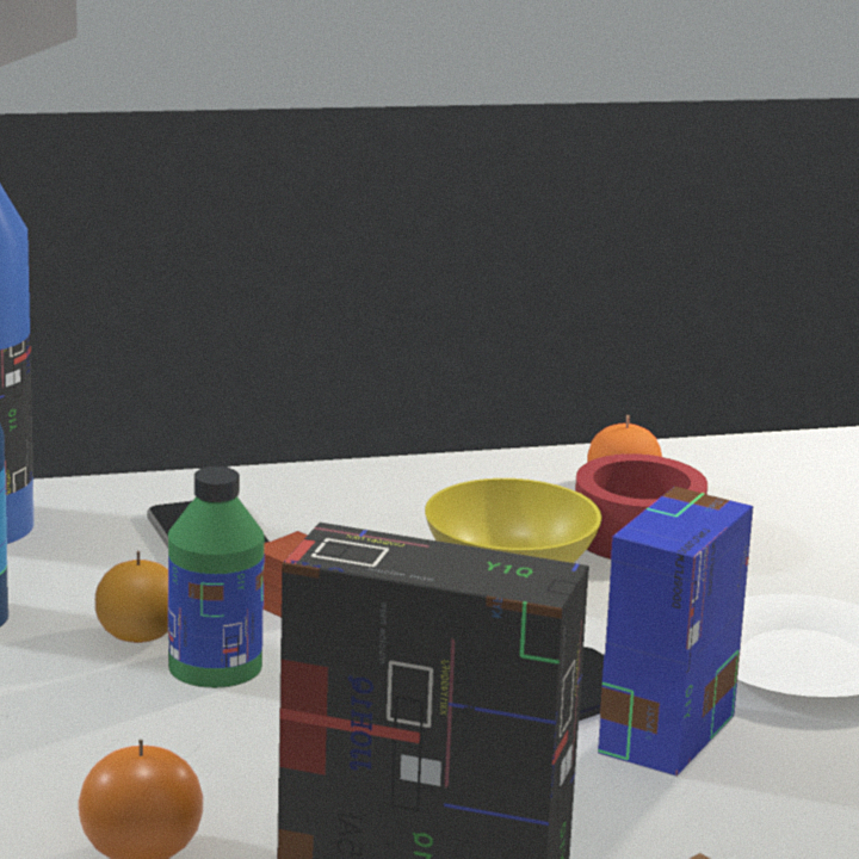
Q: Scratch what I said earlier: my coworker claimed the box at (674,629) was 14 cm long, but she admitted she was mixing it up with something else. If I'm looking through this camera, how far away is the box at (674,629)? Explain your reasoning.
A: True size ≈ 18.3 cm
Opposite edges: (660, 771), (686, 489)
Size in pixels = √((686 - 660)² + (771 - 489)²) = 283 px
Focal length ≈ 2550 px
Distance from the camera = focal length · true size / size in pixels = 2550 · 18.3 / 283 = 164.9 cm
